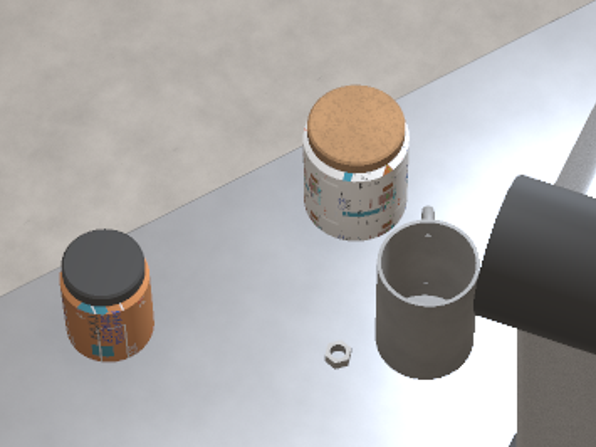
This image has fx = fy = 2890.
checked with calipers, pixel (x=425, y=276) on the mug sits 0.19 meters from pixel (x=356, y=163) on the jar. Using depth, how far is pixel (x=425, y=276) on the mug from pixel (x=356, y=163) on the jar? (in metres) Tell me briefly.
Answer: 0.19 meters, going by the figure you gave.
